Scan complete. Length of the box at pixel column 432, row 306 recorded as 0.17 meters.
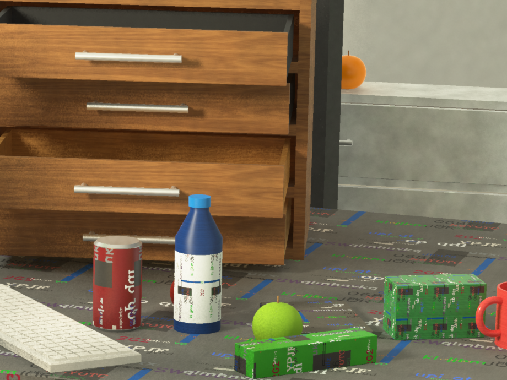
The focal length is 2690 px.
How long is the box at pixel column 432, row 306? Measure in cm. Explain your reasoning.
Actual span ~ 17.0 cm (given)
There's nothing to calculate: the length is 17.0 cm.
